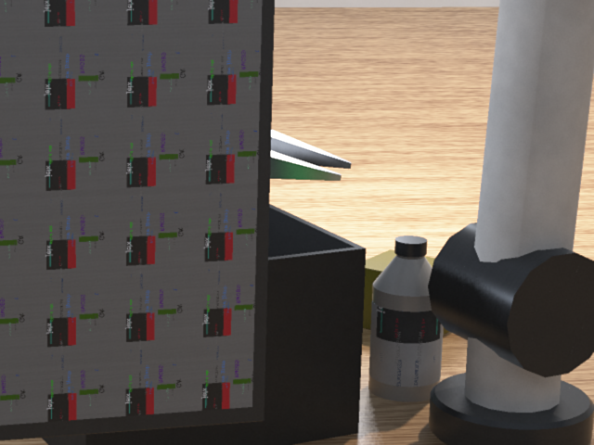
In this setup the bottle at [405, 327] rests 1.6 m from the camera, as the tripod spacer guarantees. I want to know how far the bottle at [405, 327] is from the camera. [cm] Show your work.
Depth ≈ 160.0 cm (from the question)
No estimate is needed, so the answer is 160.0 cm.
